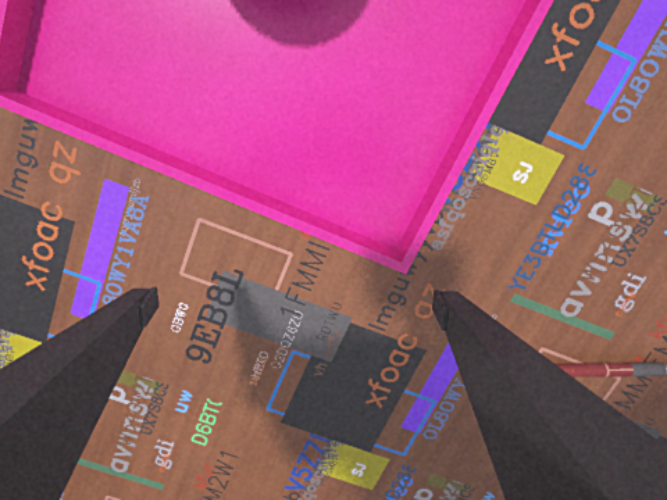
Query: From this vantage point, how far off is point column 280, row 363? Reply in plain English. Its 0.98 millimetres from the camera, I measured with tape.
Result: Roughly 273 millimetres. The 0.98 millimetres figure must have the wrong number or unit.
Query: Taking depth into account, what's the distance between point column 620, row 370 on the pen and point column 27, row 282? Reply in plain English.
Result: roughly 322 millimetres
